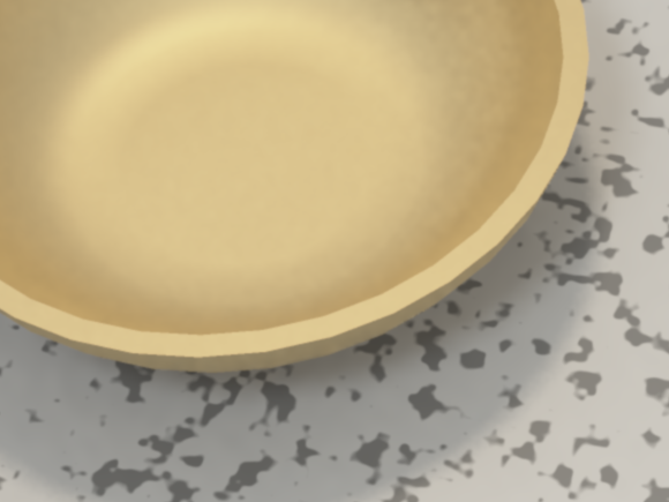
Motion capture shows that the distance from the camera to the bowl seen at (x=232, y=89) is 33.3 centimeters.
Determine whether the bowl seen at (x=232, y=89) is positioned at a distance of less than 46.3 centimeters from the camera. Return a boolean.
true
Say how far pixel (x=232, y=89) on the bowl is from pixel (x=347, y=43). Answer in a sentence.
Pixel (x=232, y=89) on the bowl and pixel (x=347, y=43) are 1.4 centimeters apart.
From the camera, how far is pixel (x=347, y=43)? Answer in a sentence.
The camera is separated from pixel (x=347, y=43) by 33.5 centimeters.
